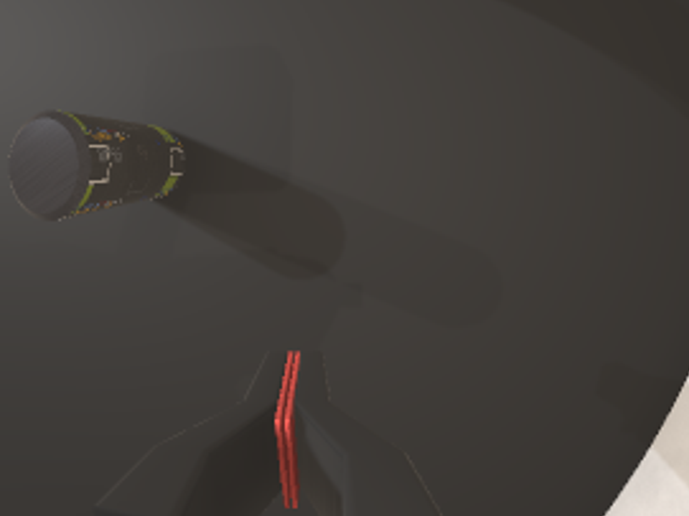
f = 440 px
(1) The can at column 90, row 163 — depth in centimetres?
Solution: The can at column 90, row 163 sits about 17 centimetres away.
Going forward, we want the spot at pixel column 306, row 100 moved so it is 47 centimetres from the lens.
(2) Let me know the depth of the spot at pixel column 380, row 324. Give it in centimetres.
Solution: Approximately 32.3 centimetres.
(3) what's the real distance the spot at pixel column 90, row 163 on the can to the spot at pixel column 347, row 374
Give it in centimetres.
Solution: My estimate is 23.9 centimetres.
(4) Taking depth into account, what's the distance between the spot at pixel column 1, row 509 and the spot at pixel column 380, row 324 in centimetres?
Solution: I'd say 56.3 centimetres.
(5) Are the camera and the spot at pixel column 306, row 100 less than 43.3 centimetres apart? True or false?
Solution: true
